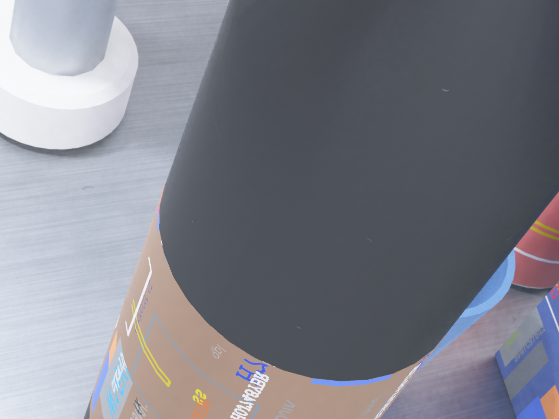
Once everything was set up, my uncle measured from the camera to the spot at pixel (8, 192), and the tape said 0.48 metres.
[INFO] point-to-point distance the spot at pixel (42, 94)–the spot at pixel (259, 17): 0.259 metres
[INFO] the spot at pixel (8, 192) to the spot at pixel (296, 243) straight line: 0.263 metres
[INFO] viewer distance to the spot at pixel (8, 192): 0.48 metres
